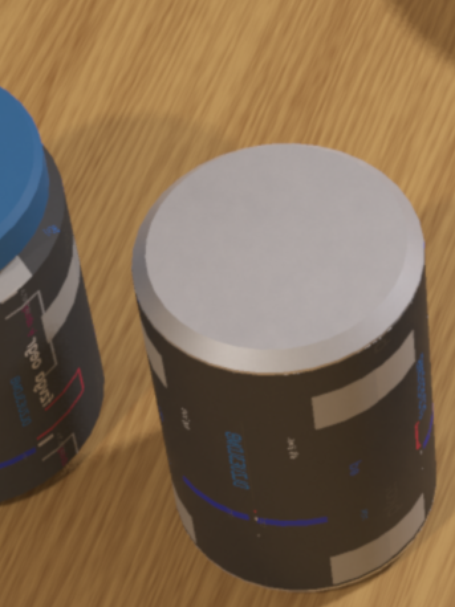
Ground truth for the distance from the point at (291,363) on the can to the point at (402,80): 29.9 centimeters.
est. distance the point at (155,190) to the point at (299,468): 23.2 centimeters
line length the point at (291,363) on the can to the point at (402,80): 29.9 centimeters
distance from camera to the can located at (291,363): 89.3 centimeters
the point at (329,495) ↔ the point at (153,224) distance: 11.6 centimeters
